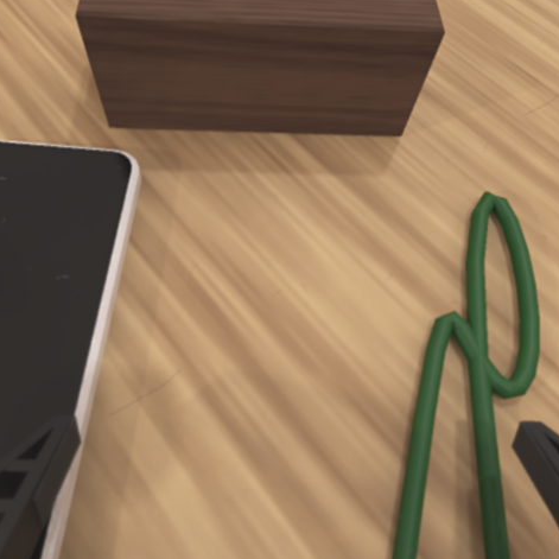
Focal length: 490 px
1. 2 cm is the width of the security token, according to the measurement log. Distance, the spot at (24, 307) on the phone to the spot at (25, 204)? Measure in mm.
37 millimeters
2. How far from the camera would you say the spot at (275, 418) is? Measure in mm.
142 millimeters
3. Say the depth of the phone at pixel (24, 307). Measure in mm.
142 millimeters
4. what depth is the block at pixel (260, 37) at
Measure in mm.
154 millimeters
